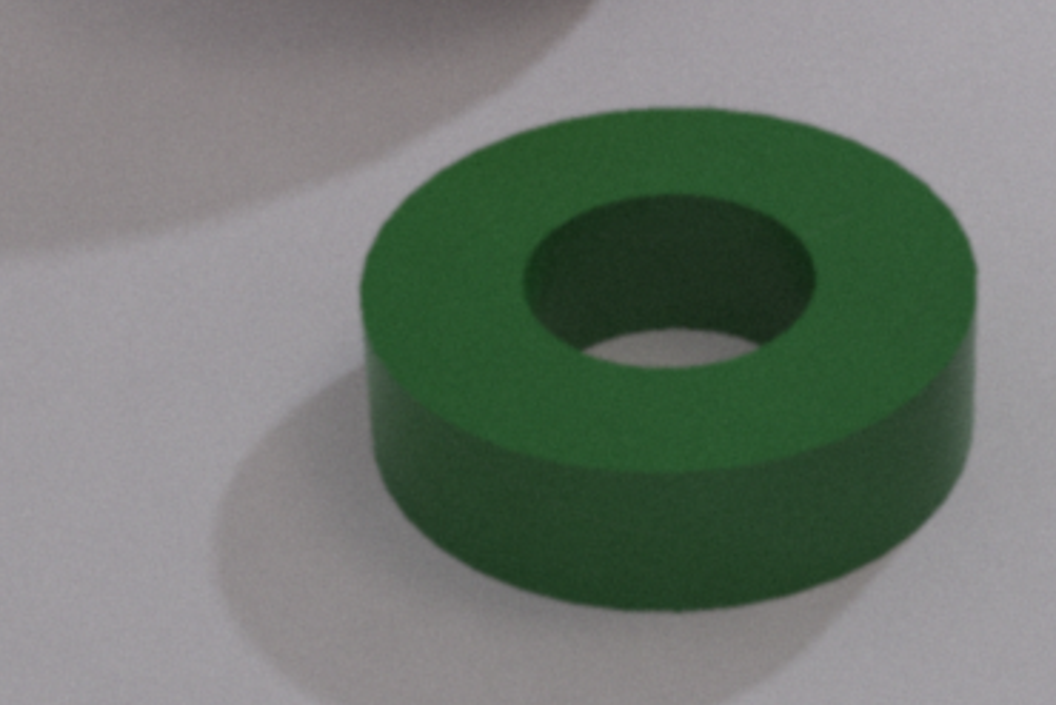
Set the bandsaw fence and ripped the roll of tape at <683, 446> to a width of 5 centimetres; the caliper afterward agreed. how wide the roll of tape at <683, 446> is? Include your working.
Actual size ≈ 5.0 cm (given)
No estimate is needed, so the answer is 5.0 cm.
